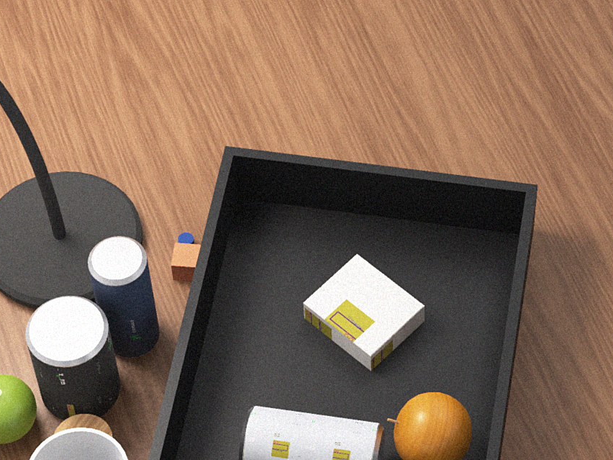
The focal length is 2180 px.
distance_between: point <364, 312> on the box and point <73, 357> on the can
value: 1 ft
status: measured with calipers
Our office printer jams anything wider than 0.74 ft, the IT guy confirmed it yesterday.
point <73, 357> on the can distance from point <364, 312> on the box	1 ft.
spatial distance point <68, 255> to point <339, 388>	1 ft.
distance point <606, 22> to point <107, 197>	2 ft.
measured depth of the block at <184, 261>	7 ft.
